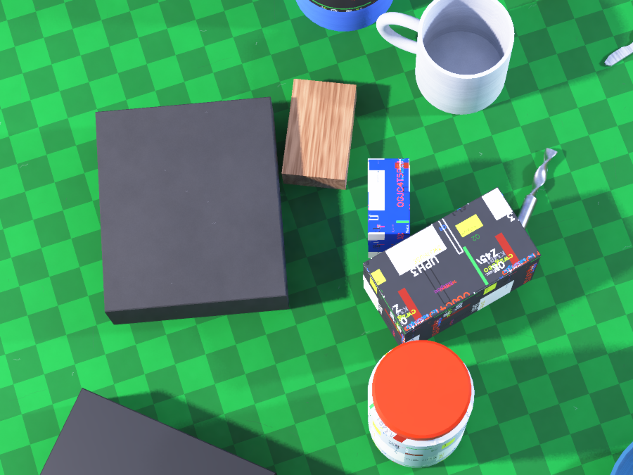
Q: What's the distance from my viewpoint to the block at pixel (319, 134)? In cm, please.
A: 127.1
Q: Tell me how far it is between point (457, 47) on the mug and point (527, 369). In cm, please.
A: 27.6
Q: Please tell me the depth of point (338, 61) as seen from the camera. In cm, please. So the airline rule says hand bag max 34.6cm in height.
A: 131.6
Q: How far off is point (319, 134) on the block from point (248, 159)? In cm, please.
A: 6.5
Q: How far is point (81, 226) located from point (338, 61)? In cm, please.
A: 25.3
